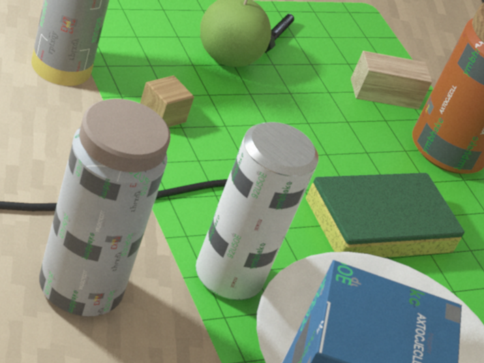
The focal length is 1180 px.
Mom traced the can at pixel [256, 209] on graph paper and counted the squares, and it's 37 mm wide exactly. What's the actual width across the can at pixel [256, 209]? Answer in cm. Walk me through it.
True size = 3.7 cm (your figure)
So the width is 3.7 cm.
